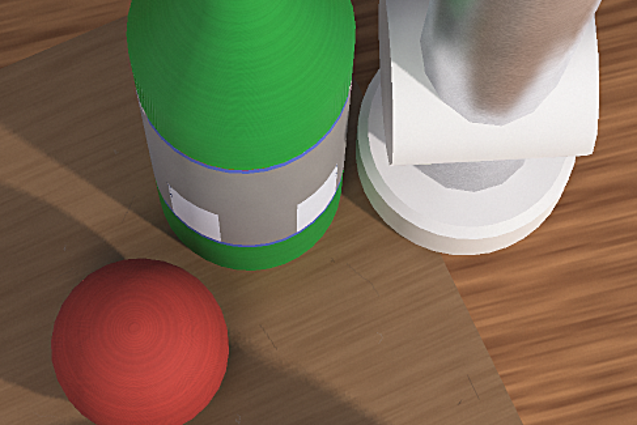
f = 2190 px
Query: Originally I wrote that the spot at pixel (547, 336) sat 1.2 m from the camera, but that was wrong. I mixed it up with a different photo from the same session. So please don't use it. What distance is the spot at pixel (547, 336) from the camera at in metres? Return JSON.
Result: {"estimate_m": 0.89}
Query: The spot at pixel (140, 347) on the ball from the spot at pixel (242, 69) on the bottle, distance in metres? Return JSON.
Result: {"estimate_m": 0.166}
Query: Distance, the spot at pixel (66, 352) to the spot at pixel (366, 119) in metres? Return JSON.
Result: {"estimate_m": 0.153}
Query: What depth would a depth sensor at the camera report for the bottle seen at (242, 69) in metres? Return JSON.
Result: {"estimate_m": 0.688}
